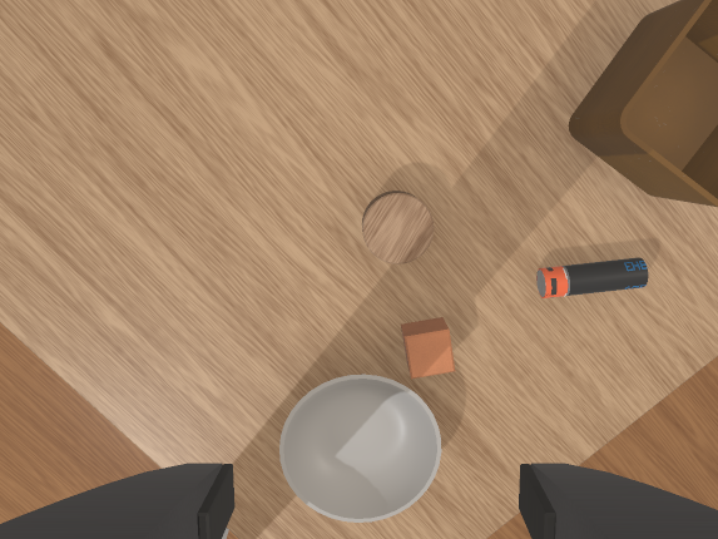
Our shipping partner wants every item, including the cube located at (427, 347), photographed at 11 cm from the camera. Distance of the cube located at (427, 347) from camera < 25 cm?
no

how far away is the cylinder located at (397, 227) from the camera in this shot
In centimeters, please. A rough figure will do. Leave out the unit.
38

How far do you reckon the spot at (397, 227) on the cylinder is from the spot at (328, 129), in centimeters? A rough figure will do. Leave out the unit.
8

